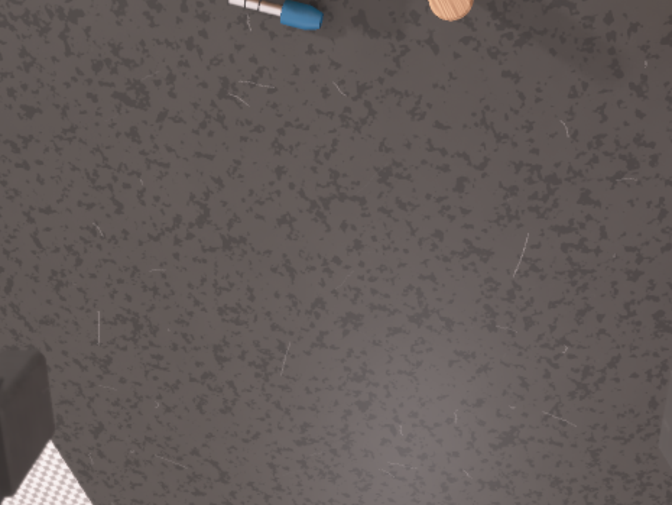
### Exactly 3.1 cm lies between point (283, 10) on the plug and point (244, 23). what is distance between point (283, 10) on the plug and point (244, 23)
3.1 cm

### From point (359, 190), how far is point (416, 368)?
13.9 cm

